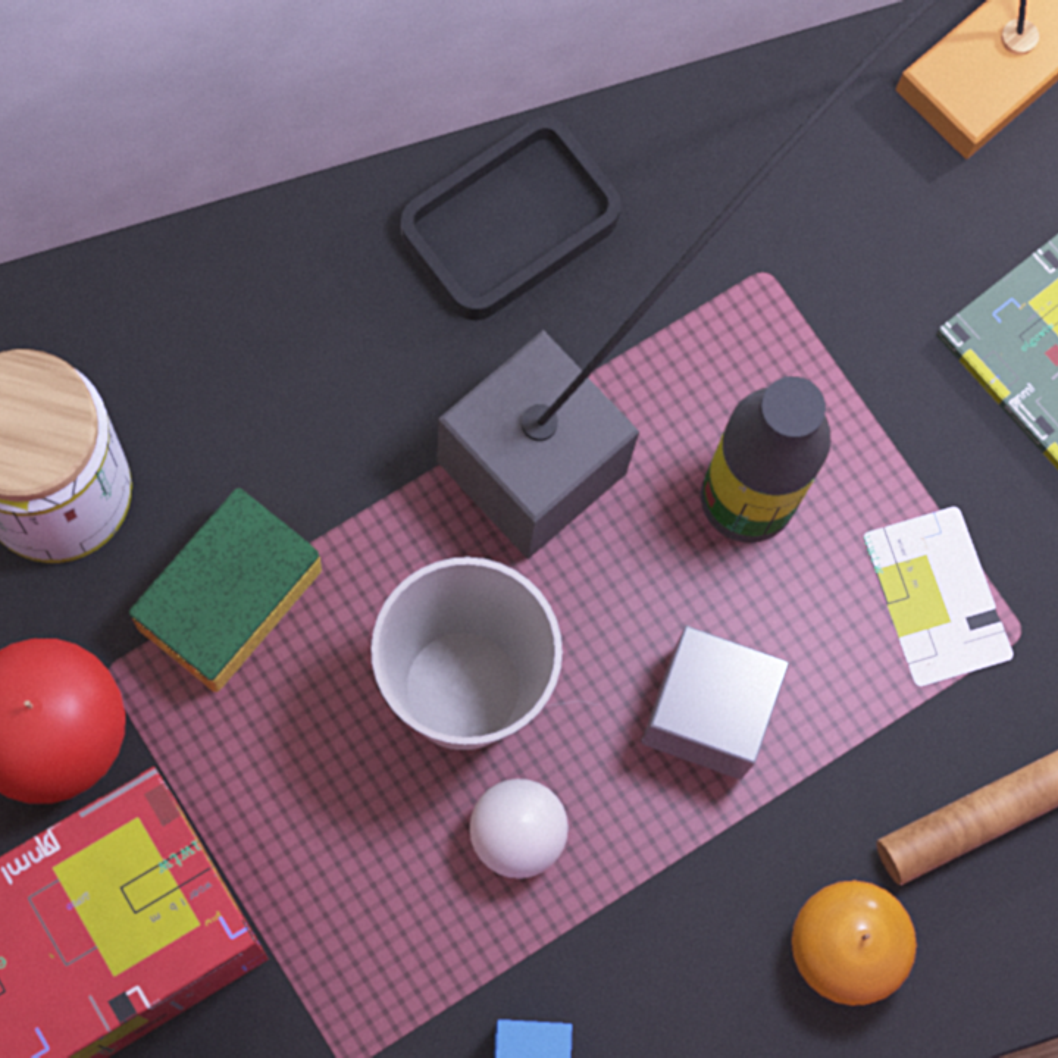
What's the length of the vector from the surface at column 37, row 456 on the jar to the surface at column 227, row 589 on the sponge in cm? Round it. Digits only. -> 13
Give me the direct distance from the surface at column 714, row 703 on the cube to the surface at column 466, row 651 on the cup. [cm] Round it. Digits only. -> 14
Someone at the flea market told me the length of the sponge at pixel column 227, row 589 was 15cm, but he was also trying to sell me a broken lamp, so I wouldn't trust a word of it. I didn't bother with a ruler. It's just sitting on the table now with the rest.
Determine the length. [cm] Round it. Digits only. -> 9
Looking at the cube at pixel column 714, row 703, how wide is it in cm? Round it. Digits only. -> 6
